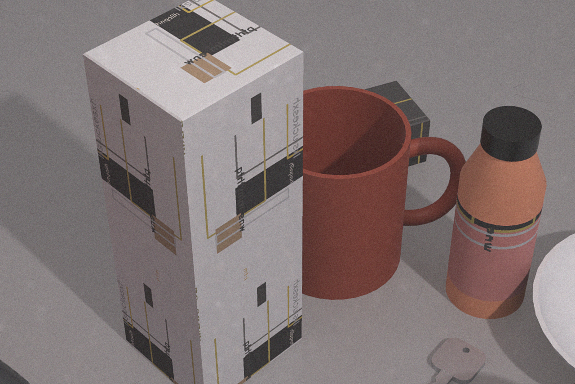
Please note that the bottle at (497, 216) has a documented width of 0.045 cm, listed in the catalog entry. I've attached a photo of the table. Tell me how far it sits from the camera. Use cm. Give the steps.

0.045 cm can't be right, so I'll go by the picture.
True size ~ 4.5 cm
Opposite edges: (456, 204), (539, 220)
Apparent size = sqrt((539 - 456)**2 + (220 - 204)**2) = 85 px
Focal length ~ 1130 px
Depth = focal length * true size / apparent size = 1130 * 4.5 / 85 = 59.8 cm
